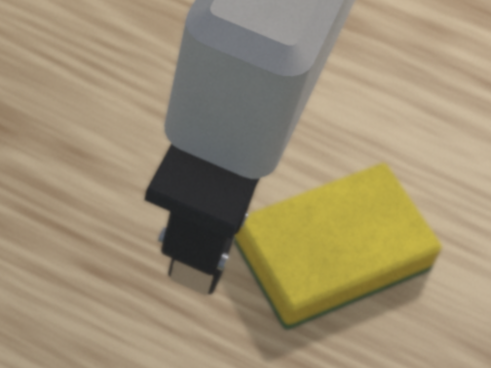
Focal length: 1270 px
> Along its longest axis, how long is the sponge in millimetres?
95 millimetres
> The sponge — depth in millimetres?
654 millimetres
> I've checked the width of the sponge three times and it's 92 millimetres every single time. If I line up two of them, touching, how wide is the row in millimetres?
184 millimetres
